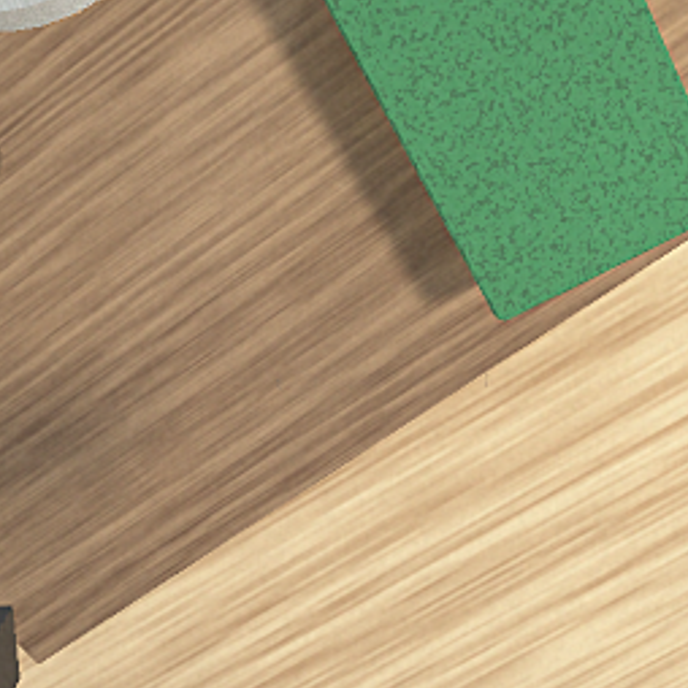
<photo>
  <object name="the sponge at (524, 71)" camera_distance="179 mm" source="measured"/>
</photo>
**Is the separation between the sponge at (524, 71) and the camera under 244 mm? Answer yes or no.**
Yes.

